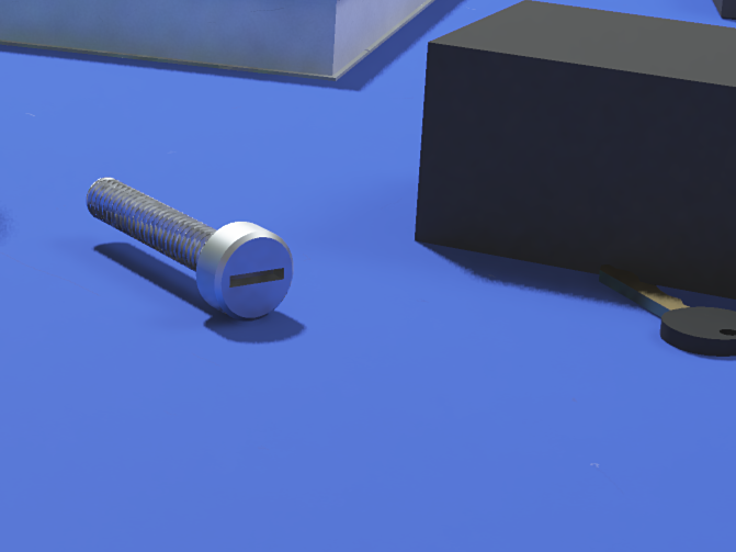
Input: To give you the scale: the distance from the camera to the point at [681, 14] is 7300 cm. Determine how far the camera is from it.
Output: Roughly 81 cm. The 7300 cm figure must have the wrong number or unit.
